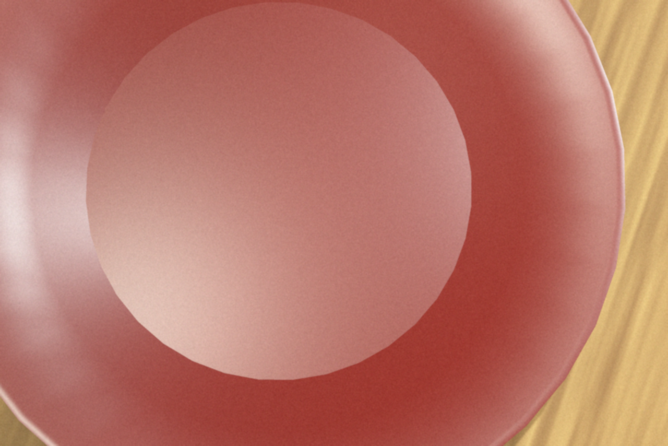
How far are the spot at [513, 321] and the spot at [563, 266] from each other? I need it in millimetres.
24 millimeters

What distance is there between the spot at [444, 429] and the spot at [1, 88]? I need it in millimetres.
179 millimeters

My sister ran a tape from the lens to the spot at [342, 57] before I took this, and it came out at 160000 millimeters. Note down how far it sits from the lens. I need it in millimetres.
It looks closer to 542 millimeters, so I'd double-check that 160000 millimeters.

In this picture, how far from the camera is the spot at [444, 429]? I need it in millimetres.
507 millimeters

